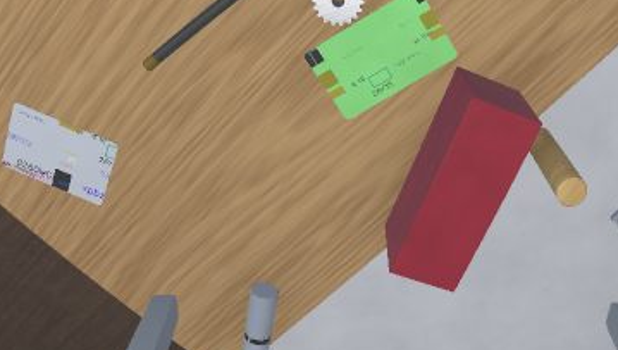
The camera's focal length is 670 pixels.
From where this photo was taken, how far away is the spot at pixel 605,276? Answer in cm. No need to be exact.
49 cm
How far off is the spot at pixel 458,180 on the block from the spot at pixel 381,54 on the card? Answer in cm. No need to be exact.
10 cm
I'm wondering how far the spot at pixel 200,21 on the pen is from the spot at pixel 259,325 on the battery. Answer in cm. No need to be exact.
23 cm
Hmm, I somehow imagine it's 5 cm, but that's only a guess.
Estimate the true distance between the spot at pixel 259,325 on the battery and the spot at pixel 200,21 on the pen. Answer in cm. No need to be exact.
23 cm
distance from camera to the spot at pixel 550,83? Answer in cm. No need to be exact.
43 cm
